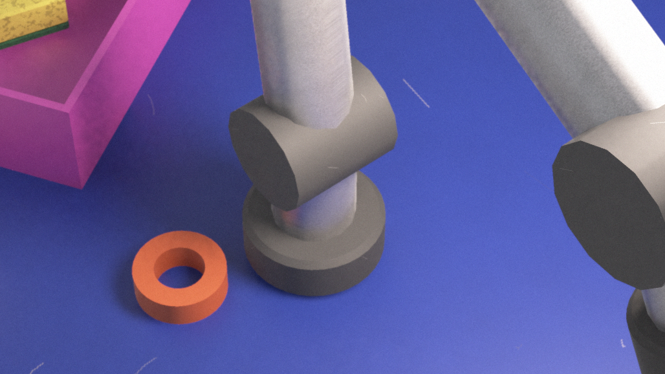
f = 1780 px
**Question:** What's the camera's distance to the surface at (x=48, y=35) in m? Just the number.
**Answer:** 1.251

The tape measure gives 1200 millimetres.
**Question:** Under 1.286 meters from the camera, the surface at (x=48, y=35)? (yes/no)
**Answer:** Yes.

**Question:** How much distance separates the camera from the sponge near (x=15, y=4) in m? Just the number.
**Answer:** 1.176

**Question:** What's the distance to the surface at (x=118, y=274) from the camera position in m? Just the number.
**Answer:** 1.075

